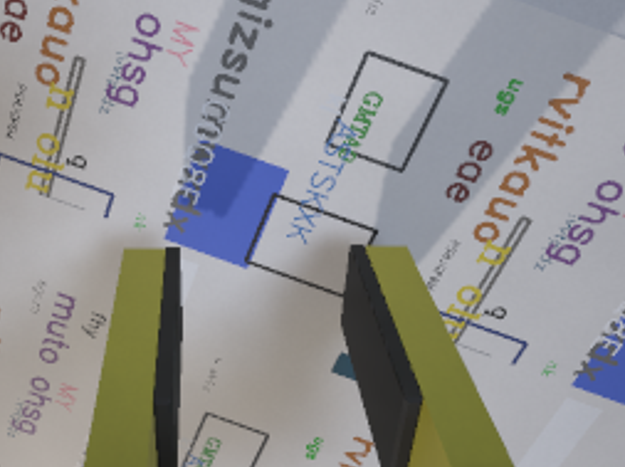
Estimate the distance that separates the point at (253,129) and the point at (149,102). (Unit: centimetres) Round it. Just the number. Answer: 2
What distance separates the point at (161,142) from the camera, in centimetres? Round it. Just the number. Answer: 11
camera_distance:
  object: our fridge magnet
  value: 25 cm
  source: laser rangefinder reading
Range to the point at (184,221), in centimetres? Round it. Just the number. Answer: 11
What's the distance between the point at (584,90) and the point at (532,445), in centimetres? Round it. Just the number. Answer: 7
